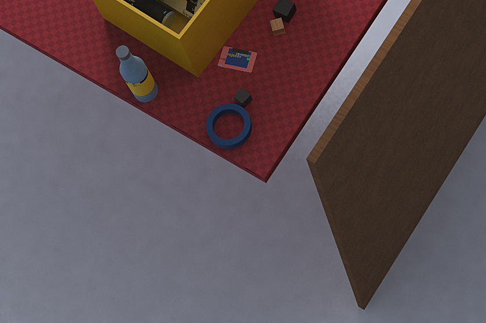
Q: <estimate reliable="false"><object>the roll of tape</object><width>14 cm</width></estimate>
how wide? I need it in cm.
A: 10 cm
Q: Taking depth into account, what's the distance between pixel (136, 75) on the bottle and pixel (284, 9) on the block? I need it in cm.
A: 40 cm
